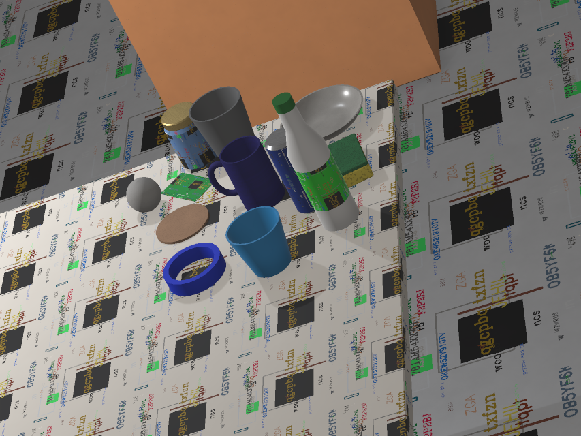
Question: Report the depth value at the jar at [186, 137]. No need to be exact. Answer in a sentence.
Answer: In camera coordinates, the jar at [186, 137] has a depth of 3.6 metres.

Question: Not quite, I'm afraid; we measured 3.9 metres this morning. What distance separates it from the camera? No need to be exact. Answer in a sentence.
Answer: The depth of the jar at [186, 137] is 3.9 metres.

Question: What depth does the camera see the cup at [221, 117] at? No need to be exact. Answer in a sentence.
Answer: The camera sees the cup at [221, 117] at a depth of 3.8 metres.

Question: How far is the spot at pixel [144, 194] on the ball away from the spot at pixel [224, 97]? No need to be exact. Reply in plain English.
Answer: Straight-line distance, the spot at pixel [144, 194] on the ball to the spot at pixel [224, 97]: 0.2 metres.

